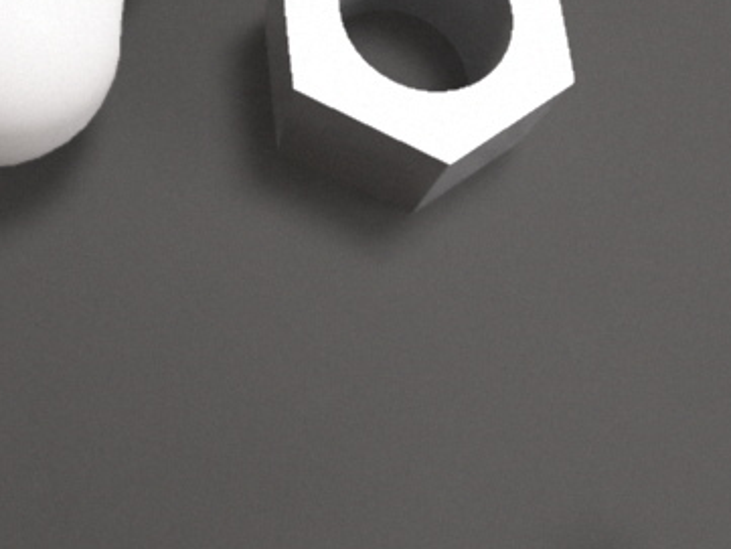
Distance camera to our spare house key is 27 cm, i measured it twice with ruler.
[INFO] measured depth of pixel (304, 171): 13.6 cm
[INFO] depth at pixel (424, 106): 12 cm
